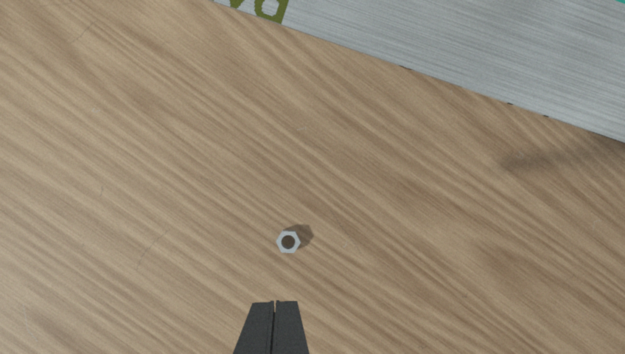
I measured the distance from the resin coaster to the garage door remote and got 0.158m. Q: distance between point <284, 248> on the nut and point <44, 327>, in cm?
15.2
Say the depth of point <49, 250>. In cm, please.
23
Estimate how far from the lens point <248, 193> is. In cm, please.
23.4
